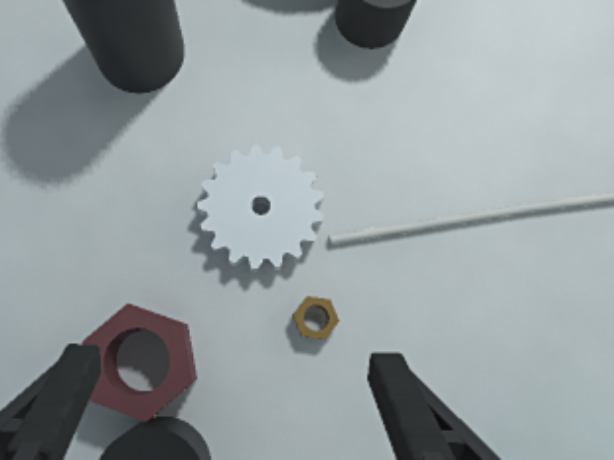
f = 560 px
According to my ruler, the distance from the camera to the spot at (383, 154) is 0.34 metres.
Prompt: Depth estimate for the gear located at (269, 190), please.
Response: 0.313 metres.

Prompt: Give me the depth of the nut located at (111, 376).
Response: 0.281 metres.

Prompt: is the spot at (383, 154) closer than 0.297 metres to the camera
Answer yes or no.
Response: No.

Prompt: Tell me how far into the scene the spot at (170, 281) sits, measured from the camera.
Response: 0.312 metres.

